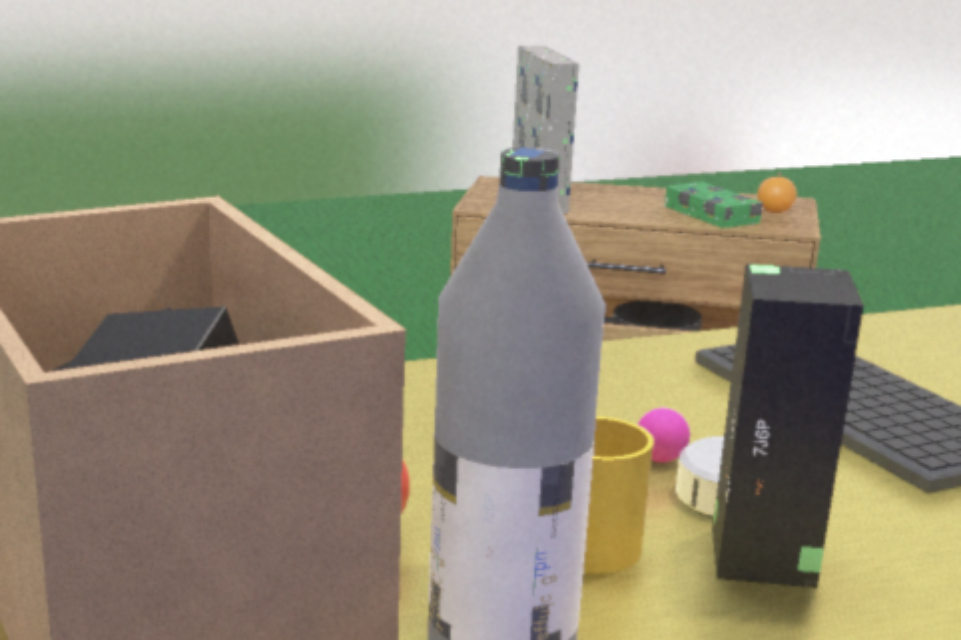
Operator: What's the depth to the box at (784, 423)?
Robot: 92.2 cm
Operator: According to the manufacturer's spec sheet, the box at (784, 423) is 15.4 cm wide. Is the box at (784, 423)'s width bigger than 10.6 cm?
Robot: yes
